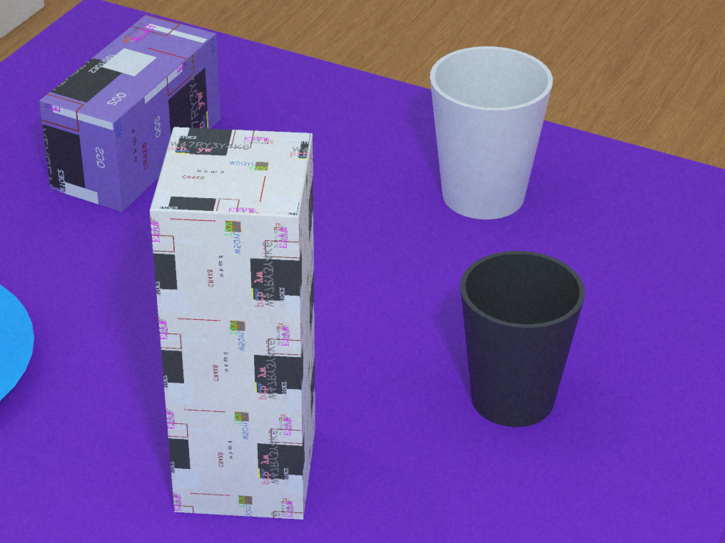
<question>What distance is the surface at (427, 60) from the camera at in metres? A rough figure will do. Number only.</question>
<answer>2.61</answer>
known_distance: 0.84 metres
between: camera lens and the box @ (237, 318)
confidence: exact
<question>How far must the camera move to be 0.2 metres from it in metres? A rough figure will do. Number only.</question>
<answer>0.64</answer>
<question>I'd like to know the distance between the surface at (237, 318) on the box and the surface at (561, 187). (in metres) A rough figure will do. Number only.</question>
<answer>0.4</answer>
